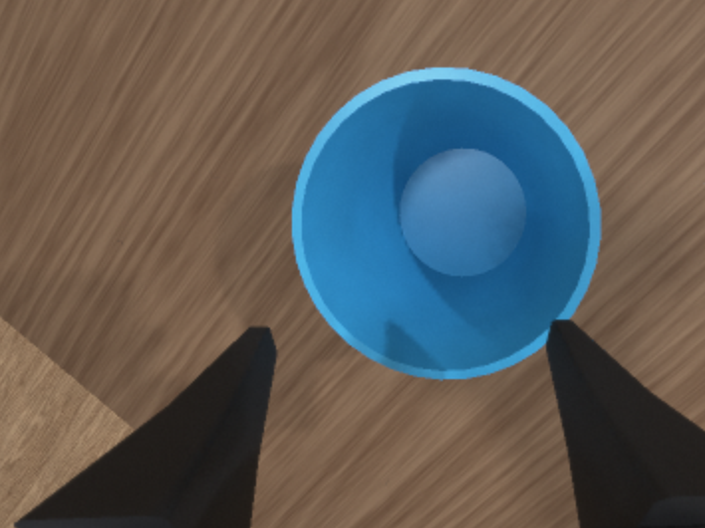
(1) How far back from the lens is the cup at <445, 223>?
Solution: 0.216 m.
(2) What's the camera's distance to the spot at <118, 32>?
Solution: 0.255 m.
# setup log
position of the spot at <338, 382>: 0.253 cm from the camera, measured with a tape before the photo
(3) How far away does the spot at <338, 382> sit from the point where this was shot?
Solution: 0.253 cm can't be right. It looks like about 0.253 m.
